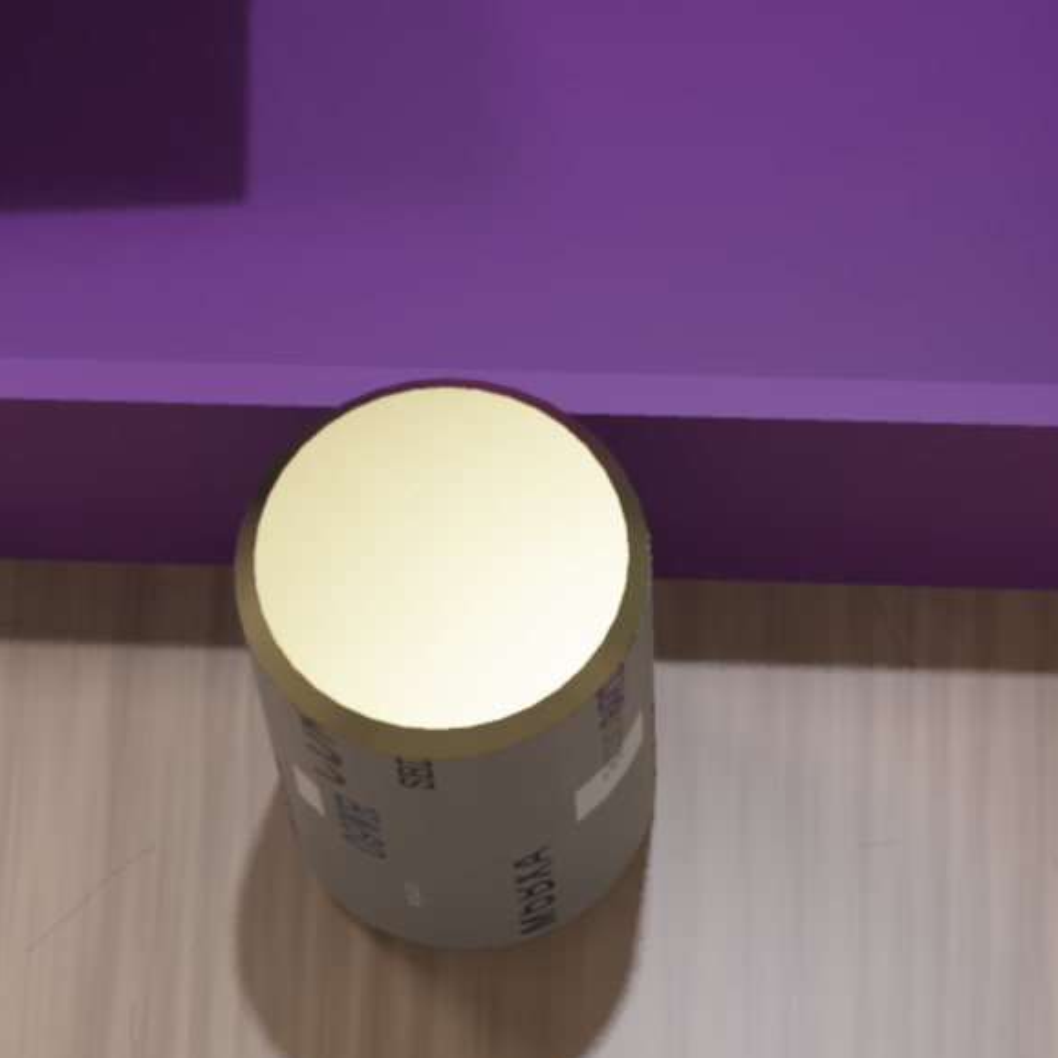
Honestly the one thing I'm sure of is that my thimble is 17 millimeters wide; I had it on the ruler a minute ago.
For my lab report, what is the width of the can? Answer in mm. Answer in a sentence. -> That'd be about 72 millimeters.
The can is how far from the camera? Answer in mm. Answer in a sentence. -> The depth is 775 millimeters.
